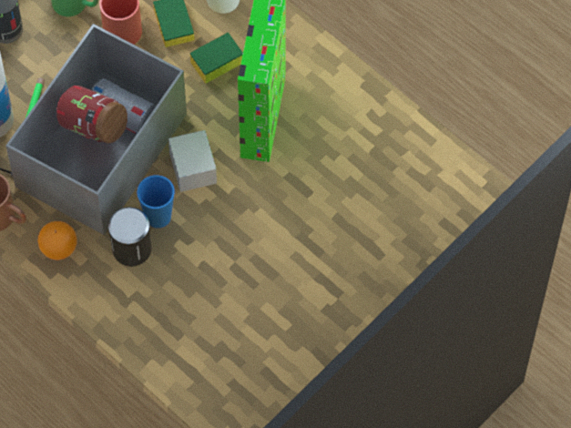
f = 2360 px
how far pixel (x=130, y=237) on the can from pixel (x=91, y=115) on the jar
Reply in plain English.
Straight-line distance, pixel (x=130, y=237) on the can to pixel (x=91, y=115) on the jar: 0.24 meters.
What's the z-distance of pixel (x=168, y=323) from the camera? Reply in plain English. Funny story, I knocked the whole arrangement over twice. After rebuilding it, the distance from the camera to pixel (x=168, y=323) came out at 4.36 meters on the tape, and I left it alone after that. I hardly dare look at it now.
The depth of pixel (x=168, y=323) is 4.36 meters.
